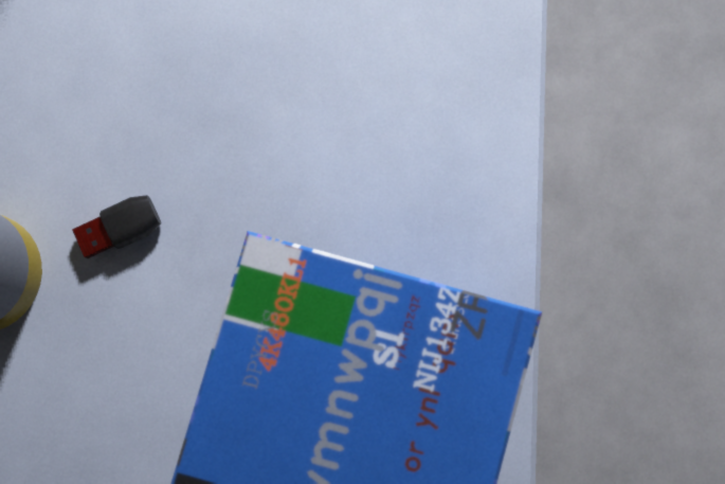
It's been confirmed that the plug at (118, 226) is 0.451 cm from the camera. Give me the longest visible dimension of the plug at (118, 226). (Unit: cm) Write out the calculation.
0.451 cm can't be right, so I'll go by the picture.
Depth: about 45.1 cm
Endpoints: (78, 244), (155, 209)
Apparent span = sqrt((155 - 78)^2 + (244 - 209)^2) = 85 px
Focal length: about 1200 px
Real span = depth * apparent span / focal length = 45.1 * 85 / 1200 = 3.2 cm
